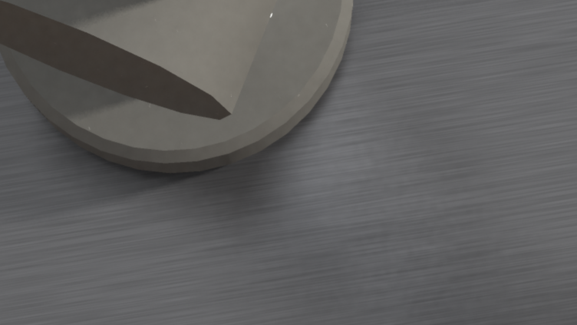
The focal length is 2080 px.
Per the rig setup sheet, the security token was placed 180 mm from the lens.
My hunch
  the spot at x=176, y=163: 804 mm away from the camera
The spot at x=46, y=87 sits 749 mm from the camera.
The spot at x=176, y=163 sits 751 mm from the camera.
